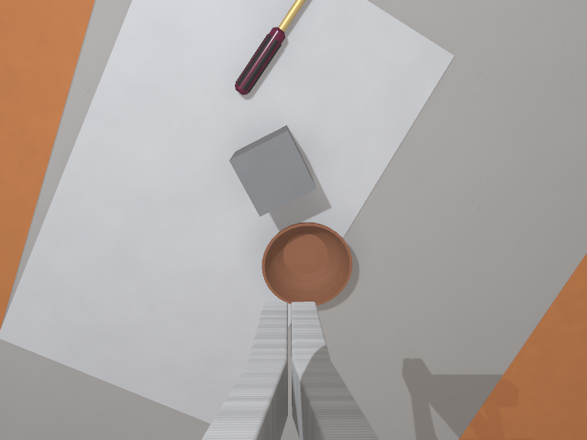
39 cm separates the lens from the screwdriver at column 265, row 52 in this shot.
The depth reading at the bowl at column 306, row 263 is 47 cm.
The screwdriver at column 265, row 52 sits 39 cm from the camera.
